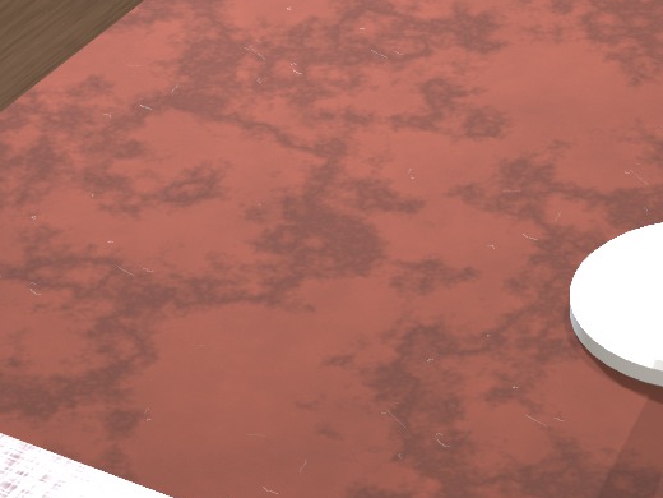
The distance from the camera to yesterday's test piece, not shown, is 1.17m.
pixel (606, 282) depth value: 1.58m.
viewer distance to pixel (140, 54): 1.77m.
